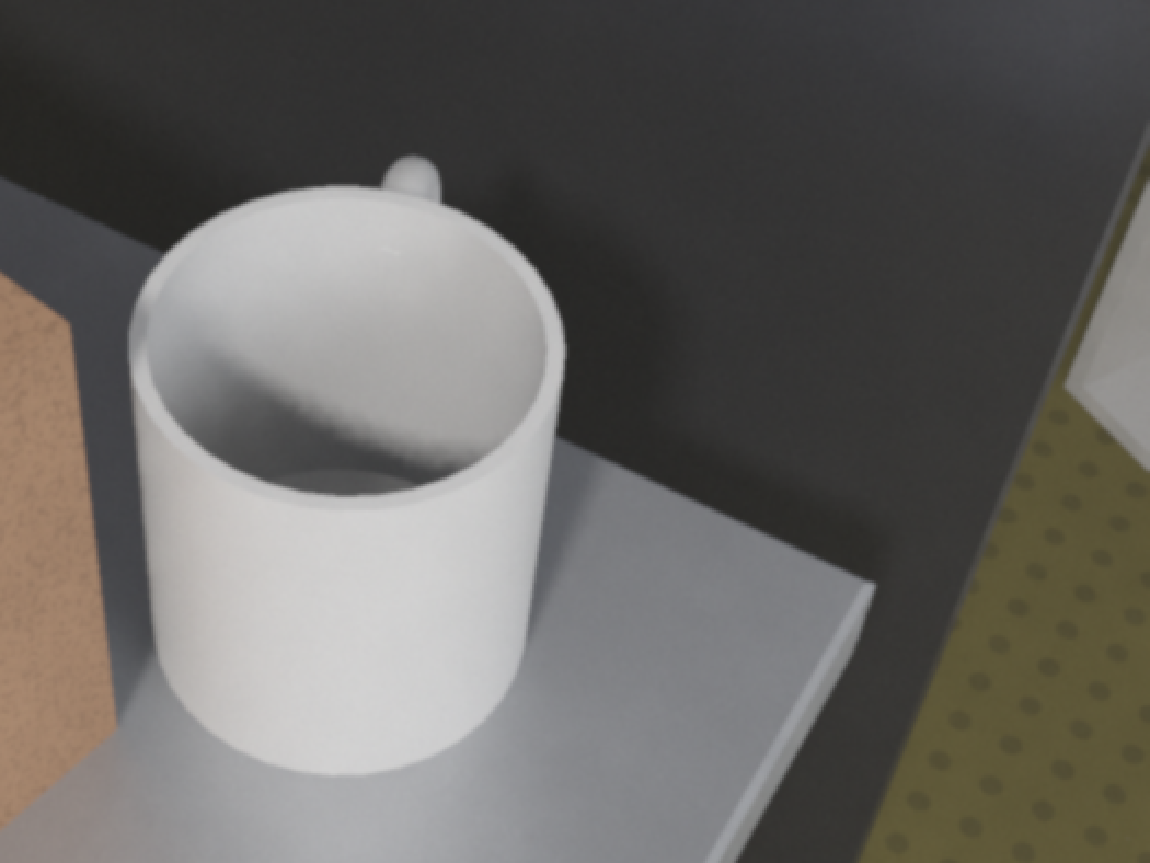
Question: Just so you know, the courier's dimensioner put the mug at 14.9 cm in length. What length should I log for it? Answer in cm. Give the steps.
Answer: Real size: about 14.9 cm (as stated)
No estimate is needed, so the answer is 14.9 cm.
